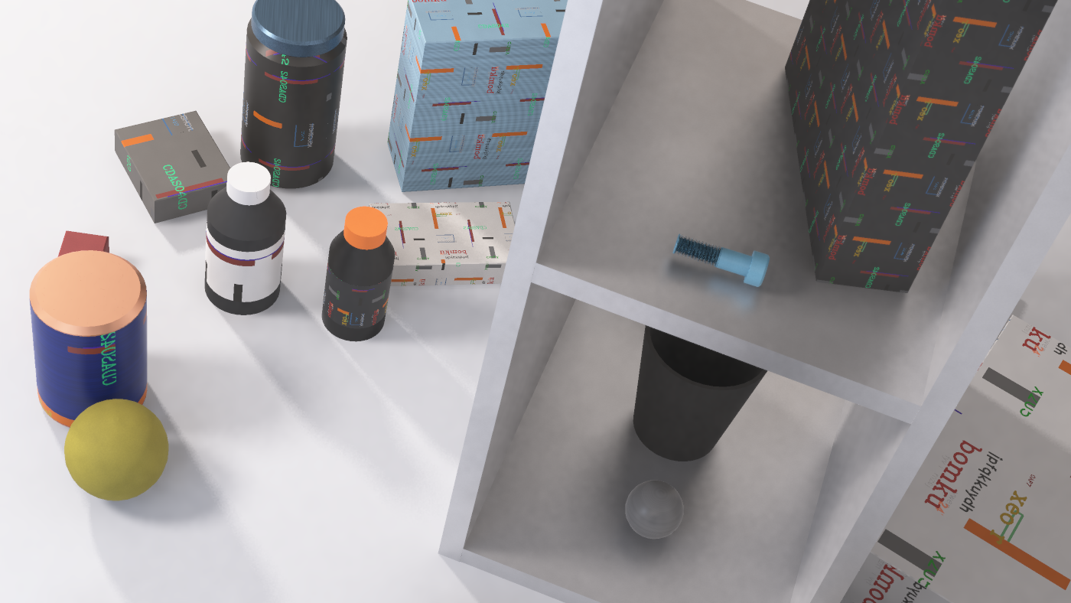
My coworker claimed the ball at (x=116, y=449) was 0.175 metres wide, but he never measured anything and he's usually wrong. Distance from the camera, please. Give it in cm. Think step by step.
True size ≈ 6.5 cm
Opposite edges: (64, 449), (167, 449)
Apparent size = 167 − 64 = 103 px
Focal length ≈ 1640 px
Distance from the camera = focal length × true size / apparent size = 1640 × 6.5 / 103 = 103.5 cm
